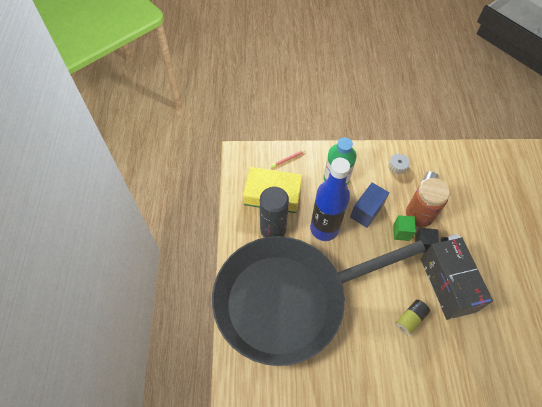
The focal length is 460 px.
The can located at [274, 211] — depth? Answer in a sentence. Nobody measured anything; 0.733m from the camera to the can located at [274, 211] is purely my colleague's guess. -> The camera depth at the can located at [274, 211] is 0.813m.
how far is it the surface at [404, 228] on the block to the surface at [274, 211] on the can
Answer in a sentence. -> The segment joining the surface at [404, 228] on the block and the surface at [274, 211] on the can has a length of 0.272m.
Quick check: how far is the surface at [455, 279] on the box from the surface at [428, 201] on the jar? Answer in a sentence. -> A string stretched from the surface at [455, 279] on the box to the surface at [428, 201] on the jar would measure 0.15m.
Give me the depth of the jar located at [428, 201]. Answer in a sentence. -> Seen from the camera, the jar located at [428, 201] lies at a depth of 0.863m.
